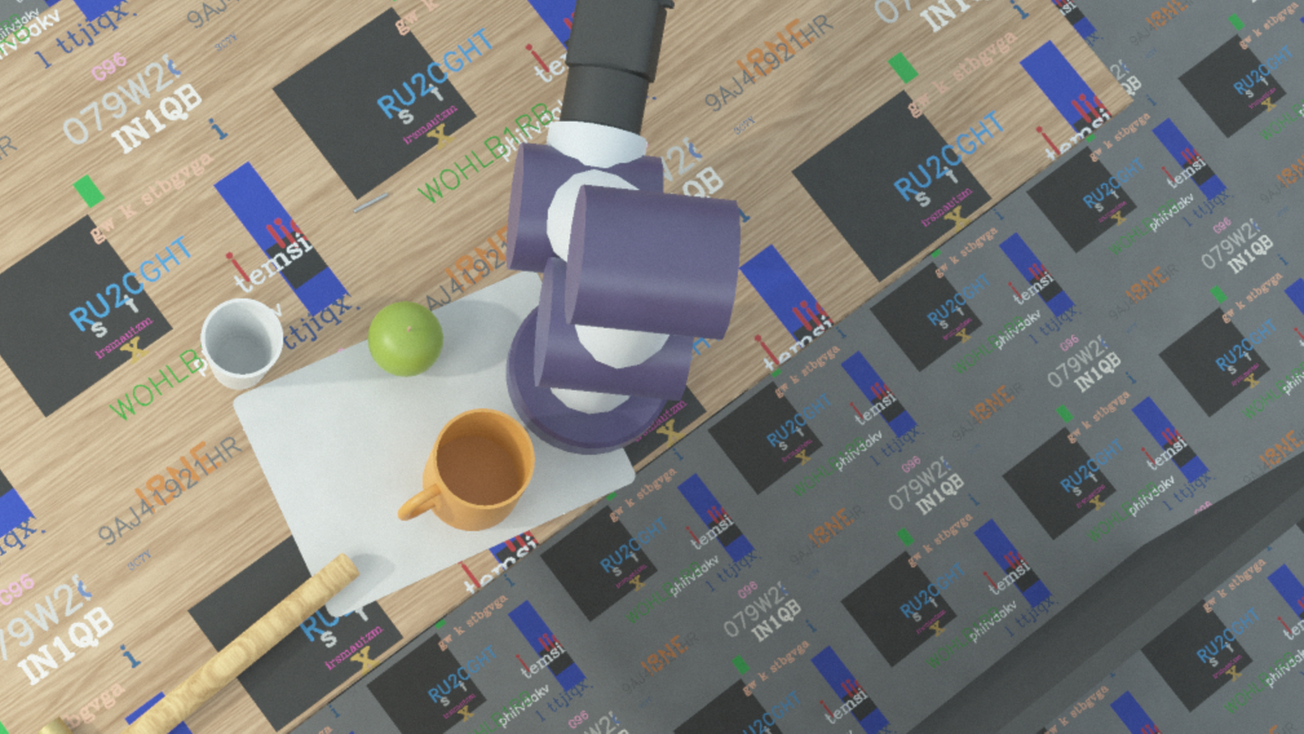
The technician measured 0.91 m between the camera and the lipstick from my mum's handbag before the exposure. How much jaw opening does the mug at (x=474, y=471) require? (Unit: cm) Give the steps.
Distance from the camera: about 273.7 cm
Endpoints: (430, 454), (517, 501)
Span in pixels = sqrt((517 - 430)^2 + (501 - 454)^2) = 99 px
Focal length: about 3160 px
Actual span = distance from the camera * span in pixels / focal length = 273.7 * 99 / 3160 = 8.6 cm
